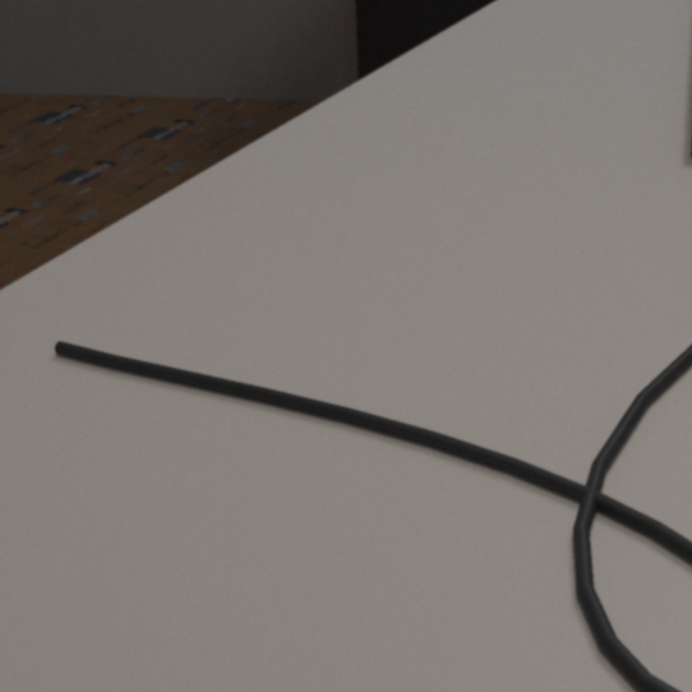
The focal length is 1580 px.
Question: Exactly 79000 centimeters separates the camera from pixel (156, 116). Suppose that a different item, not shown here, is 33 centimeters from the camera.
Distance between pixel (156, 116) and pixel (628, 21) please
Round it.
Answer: 311 centimeters

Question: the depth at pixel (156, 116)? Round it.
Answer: I think there's been a mix-up: it looks like 378 centimeters, not 79000 centimeters.

